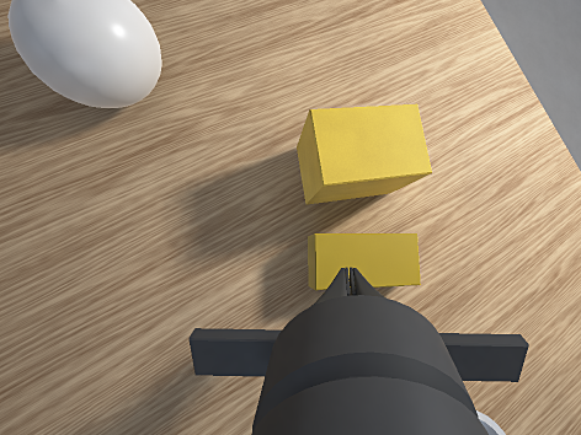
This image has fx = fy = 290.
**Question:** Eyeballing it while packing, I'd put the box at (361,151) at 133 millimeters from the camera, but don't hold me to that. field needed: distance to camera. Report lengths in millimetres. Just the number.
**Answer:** 162

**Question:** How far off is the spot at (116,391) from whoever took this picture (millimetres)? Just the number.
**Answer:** 192

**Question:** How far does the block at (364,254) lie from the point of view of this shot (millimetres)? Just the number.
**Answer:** 187

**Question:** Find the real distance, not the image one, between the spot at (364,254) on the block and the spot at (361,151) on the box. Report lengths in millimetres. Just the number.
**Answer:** 68

